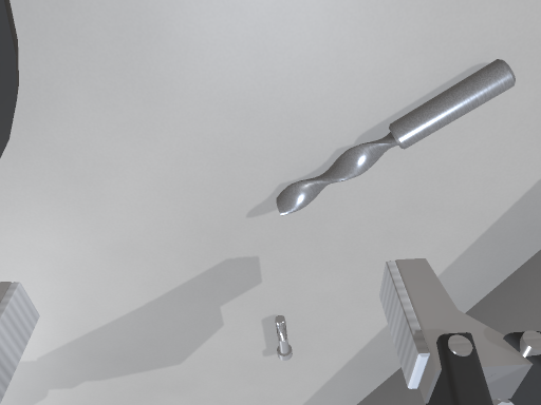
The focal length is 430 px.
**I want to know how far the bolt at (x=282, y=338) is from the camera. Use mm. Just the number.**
170

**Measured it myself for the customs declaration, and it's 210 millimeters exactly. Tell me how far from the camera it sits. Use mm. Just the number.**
210

